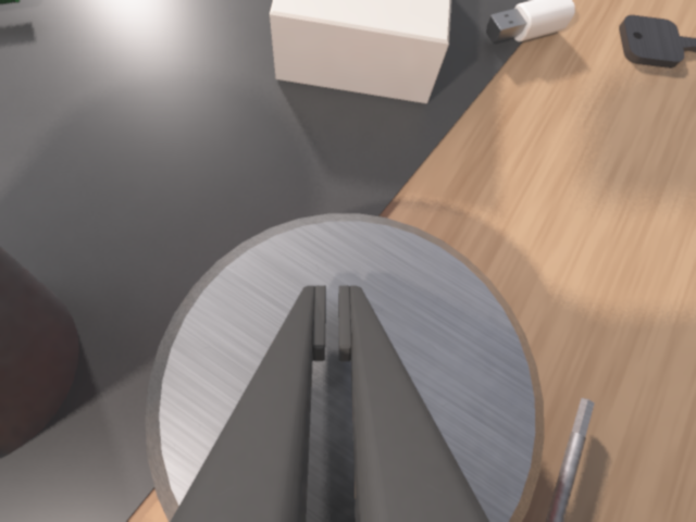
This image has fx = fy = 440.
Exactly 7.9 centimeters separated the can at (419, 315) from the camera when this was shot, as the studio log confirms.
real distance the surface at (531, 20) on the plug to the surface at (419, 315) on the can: 11 centimeters
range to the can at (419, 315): 7.9 centimeters
